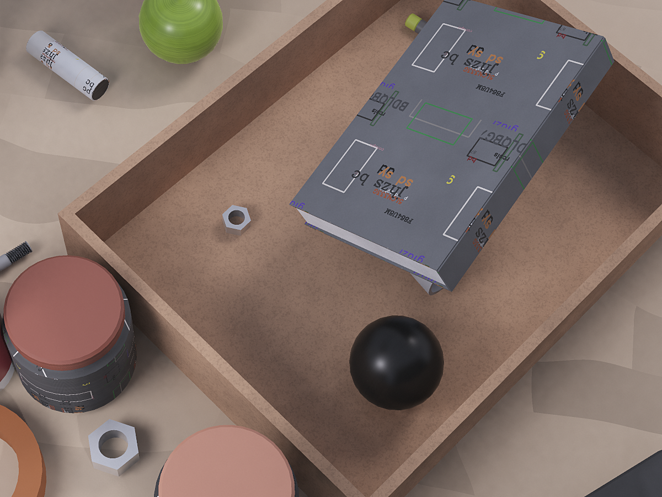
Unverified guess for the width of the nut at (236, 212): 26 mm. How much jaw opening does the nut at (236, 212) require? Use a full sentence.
The nut at (236, 212) measures 22 mm across.
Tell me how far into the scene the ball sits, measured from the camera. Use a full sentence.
The depth at the ball is 900 mm.
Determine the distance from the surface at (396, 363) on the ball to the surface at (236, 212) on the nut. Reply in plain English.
Straight-line distance, the surface at (396, 363) on the ball to the surface at (236, 212) on the nut: 190 mm.
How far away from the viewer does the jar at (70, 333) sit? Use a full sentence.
Seen from the camera, the jar at (70, 333) lies at a depth of 862 mm.
